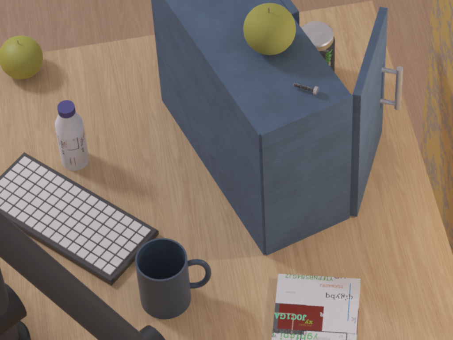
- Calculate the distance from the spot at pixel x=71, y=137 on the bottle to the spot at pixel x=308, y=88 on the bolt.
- 0.48 m
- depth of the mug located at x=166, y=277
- 2.91 m
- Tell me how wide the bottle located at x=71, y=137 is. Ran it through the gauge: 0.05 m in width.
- 0.05 m
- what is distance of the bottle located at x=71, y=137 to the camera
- 3.12 m
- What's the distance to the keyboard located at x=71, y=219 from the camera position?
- 3.11 m
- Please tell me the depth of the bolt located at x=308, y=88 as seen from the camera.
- 2.84 m
